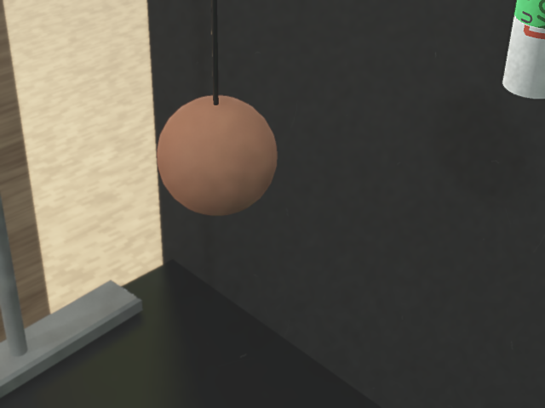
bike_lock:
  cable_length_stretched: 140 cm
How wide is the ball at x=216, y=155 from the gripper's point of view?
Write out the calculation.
Distance from the camera ~ 31.9 cm
Edges: (157, 155), (276, 155)
Span in pixels = 276 - 157 = 119 px
Focal length ~ 920 px
Real span = distance from the camera * span in pixels / focal length = 31.9 * 119 / 920 = 4.1 cm
